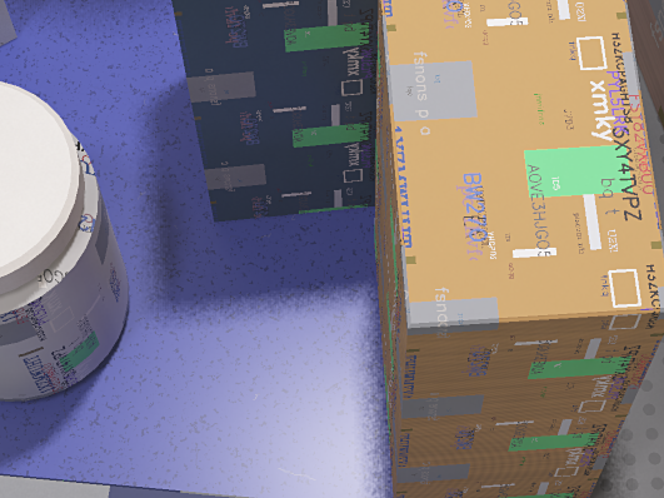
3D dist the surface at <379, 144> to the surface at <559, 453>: 105 mm
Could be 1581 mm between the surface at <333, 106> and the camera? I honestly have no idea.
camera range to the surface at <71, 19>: 630 mm
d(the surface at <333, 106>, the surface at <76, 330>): 107 mm
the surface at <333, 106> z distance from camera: 526 mm
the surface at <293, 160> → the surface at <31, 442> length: 127 mm
